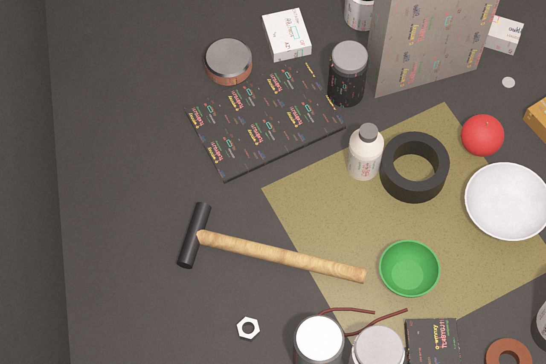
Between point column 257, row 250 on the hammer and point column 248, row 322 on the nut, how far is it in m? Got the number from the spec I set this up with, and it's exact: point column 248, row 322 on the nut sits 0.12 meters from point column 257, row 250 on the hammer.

0.12 meters

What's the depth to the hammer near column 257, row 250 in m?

1.57 meters

